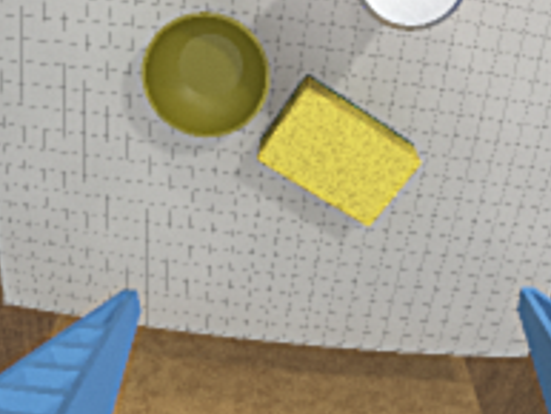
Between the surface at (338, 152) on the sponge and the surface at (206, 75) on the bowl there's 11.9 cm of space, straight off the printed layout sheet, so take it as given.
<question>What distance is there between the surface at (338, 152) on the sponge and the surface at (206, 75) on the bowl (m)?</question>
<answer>0.119m</answer>
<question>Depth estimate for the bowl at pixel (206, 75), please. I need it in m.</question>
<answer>approx. 0.484m</answer>
